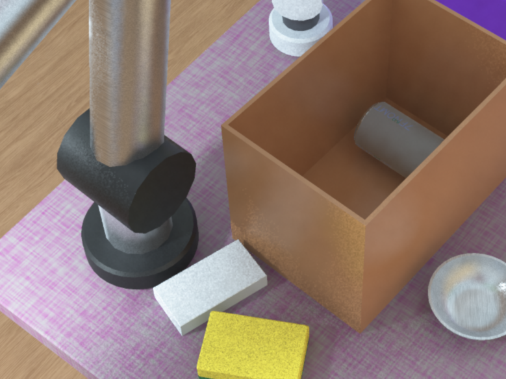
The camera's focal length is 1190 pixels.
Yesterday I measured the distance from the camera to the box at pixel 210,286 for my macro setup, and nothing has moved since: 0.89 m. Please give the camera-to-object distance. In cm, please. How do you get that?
Distance ≈ 89.0 cm (given)
So the depth is 89.0 cm.
